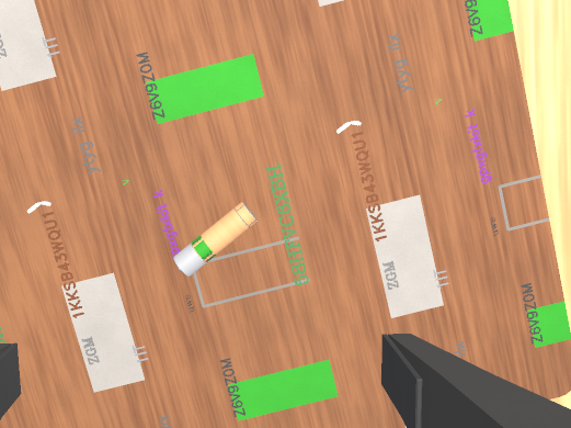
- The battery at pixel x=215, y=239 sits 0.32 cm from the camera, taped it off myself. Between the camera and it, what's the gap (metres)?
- It looks closer to 0.323 m, so I'd double-check that 0.32 cm.
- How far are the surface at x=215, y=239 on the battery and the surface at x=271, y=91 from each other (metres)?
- approximately 0.088 m
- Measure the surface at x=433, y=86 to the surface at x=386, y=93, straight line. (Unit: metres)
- approximately 0.026 m
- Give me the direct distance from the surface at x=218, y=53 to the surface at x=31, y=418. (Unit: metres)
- approximately 0.24 m
